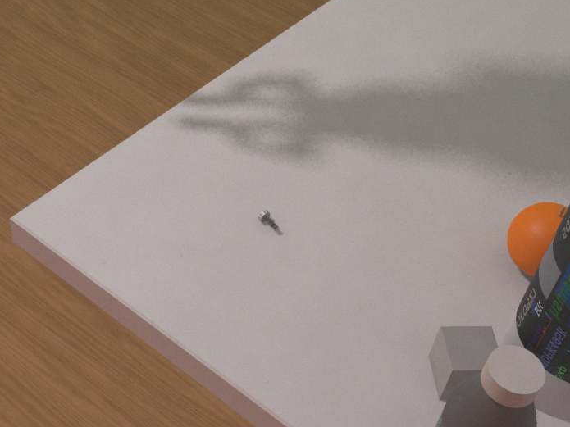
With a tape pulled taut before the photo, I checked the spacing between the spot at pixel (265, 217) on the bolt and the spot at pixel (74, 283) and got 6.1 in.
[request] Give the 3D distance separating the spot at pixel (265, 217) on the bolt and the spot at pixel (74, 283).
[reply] 6.1 in
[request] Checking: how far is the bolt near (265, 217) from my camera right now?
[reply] Approximately 28.1 in
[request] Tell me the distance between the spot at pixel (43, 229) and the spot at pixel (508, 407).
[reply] Approximately 14.8 in
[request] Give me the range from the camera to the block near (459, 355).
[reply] Approximately 23.9 in
